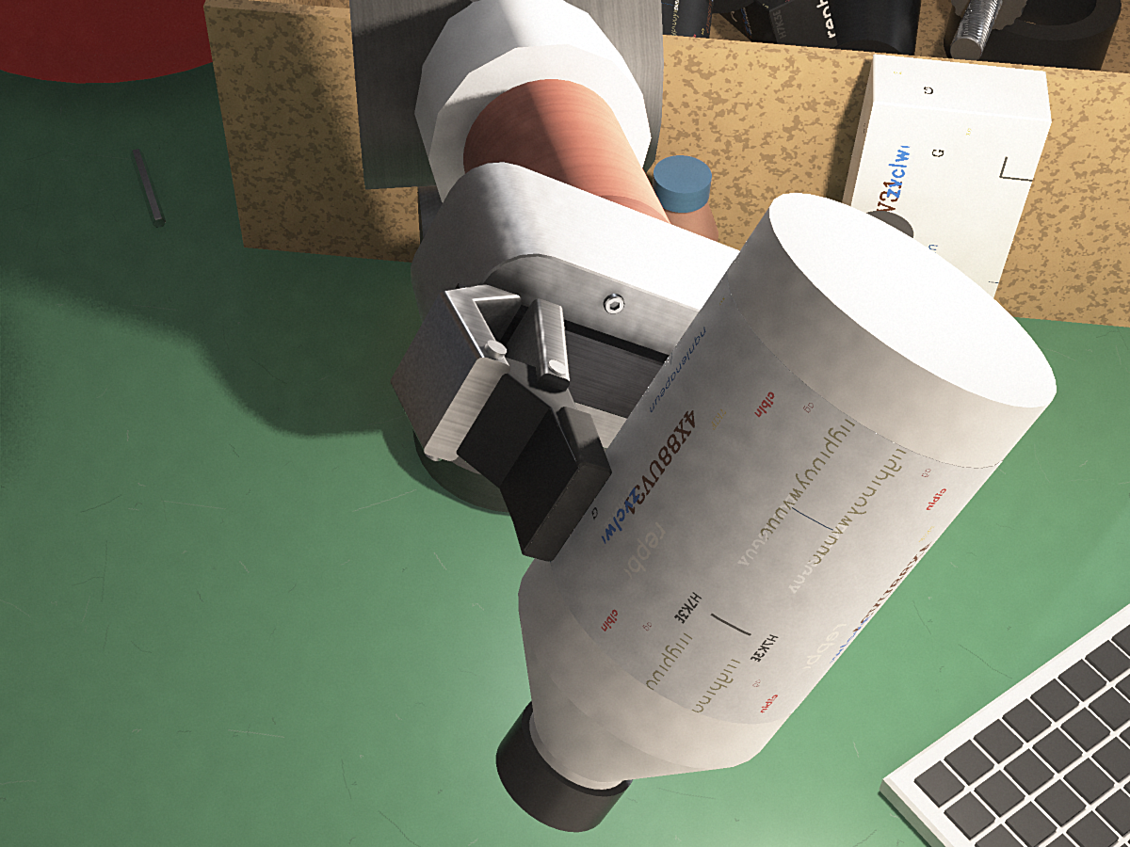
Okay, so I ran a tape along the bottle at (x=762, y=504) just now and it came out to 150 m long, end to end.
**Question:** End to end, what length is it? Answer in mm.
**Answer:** 150 m can't be right. It looks like about 153mm.

